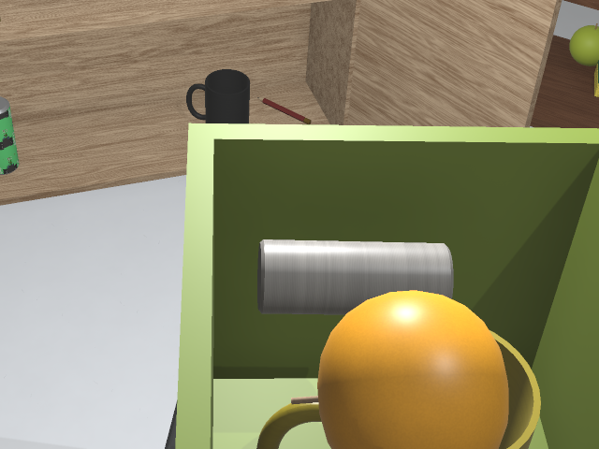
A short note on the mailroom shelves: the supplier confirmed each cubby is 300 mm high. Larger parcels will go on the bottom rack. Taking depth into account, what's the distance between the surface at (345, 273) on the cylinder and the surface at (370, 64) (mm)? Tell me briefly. Looks like 1351 millimeters.
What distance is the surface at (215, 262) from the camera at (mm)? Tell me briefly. Looks like 515 millimeters.
